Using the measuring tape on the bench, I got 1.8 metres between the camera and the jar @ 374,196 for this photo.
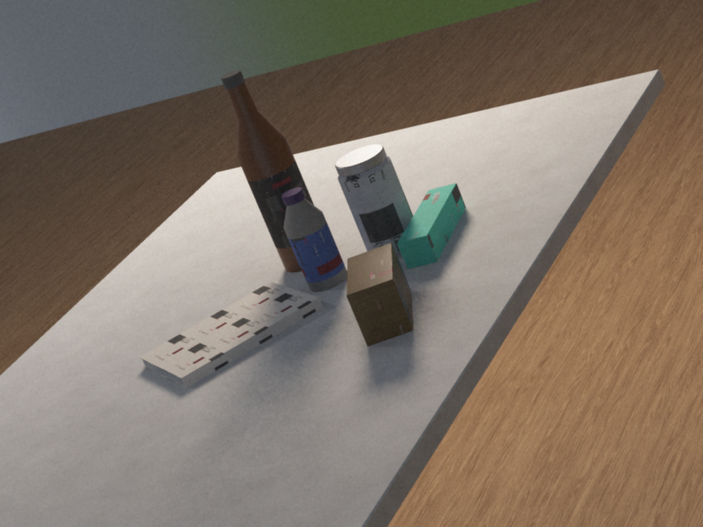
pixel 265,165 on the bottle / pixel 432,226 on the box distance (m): 0.2
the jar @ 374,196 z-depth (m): 1.8
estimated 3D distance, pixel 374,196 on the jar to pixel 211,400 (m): 0.3
